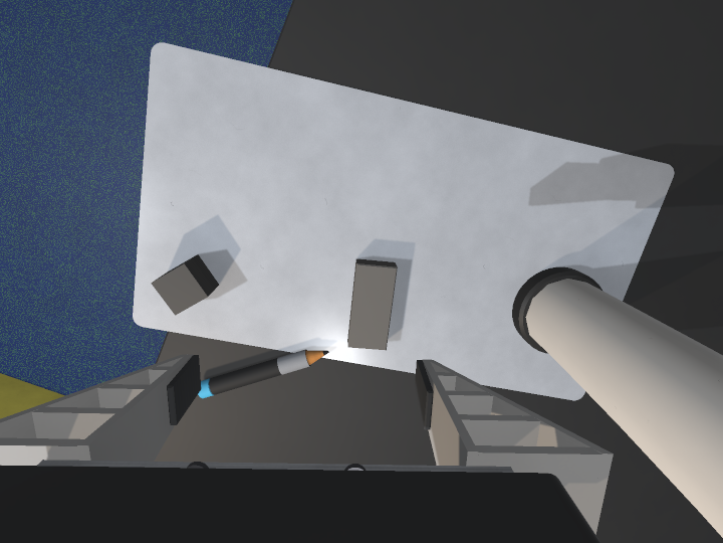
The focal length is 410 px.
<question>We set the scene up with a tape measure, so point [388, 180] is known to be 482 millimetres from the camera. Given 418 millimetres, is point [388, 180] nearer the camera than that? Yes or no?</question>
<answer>no</answer>
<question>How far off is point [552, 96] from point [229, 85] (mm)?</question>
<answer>364 millimetres</answer>
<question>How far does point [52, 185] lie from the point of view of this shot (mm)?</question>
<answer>1387 millimetres</answer>
